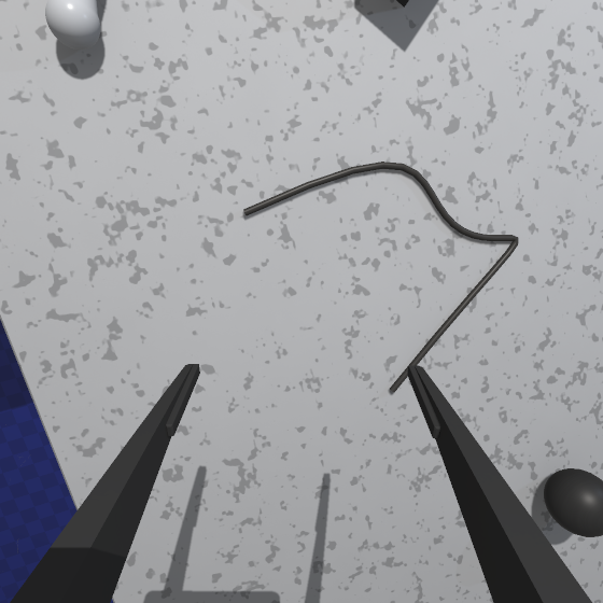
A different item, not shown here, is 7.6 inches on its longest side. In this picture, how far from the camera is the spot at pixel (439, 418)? 4.2 inches
